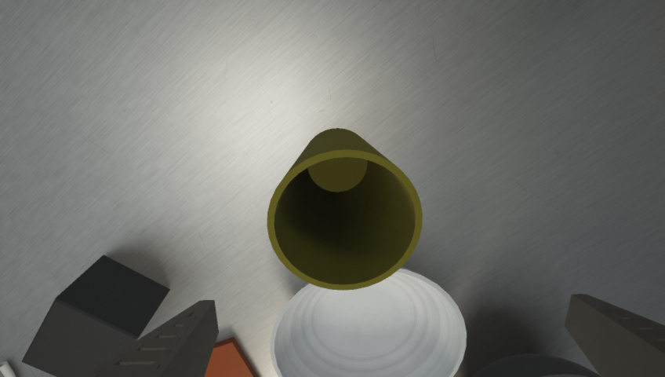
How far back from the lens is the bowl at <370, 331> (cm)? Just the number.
28.1
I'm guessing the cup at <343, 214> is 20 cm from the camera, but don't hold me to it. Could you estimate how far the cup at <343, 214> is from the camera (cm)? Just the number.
21.3
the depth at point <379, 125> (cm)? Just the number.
22.7
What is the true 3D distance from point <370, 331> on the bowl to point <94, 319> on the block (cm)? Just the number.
19.1
